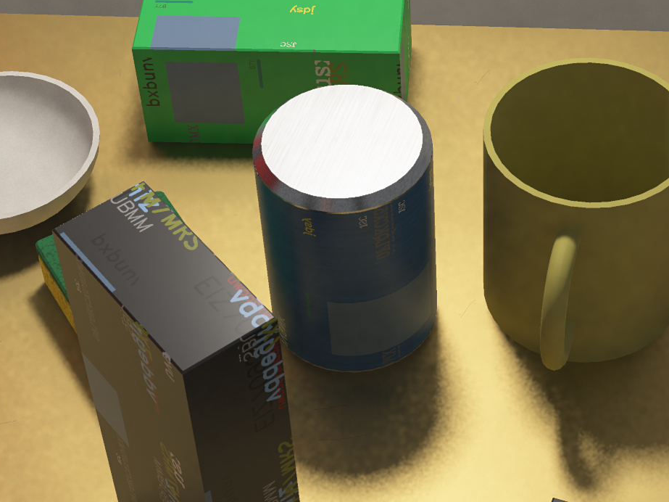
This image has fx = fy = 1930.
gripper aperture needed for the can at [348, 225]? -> Around 7.2 cm across.
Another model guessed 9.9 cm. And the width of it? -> roughly 7.2 cm
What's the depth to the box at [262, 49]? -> I'd estimate 89.9 cm.
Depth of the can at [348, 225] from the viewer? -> 77.3 cm or so.
